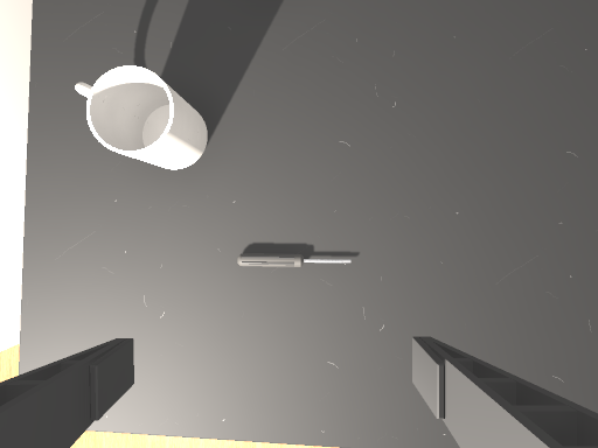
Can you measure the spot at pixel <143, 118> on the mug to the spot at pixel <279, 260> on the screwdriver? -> 21 centimeters
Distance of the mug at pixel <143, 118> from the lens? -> 44.4 centimeters
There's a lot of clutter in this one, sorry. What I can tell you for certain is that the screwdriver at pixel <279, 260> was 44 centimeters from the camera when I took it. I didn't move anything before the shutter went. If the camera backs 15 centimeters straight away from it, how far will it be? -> 59 centimeters
